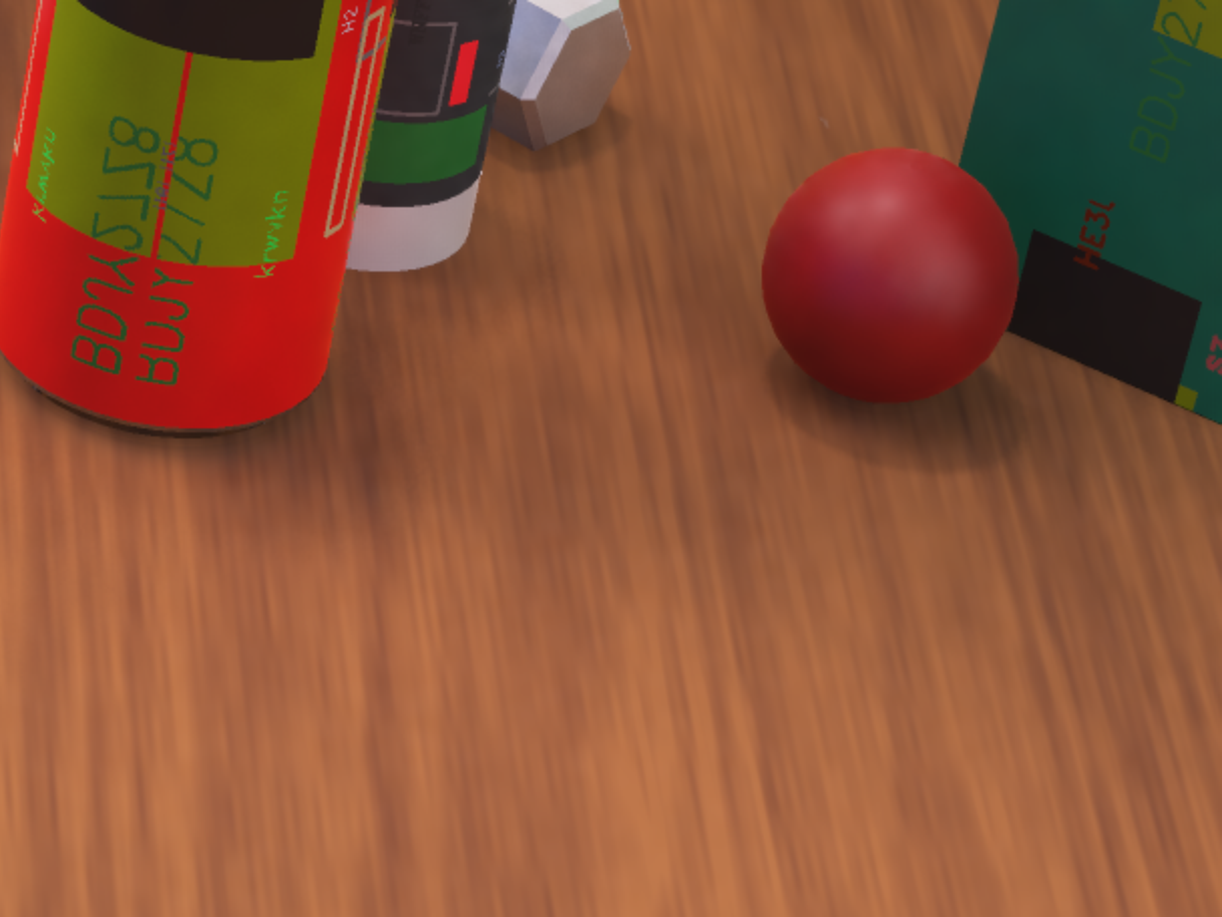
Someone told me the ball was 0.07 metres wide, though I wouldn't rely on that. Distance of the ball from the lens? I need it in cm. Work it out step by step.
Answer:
Real size ≈ 4.9 cm
Endpoints: (784, 204), (995, 345)
Size in pixels = √((995 - 784)² + (345 - 204)²) = 254 px
Focal length ≈ 7470 px
Depth = focal length · real size / size in pixels = 7470 · 4.9 / 254 = 144.1 cm
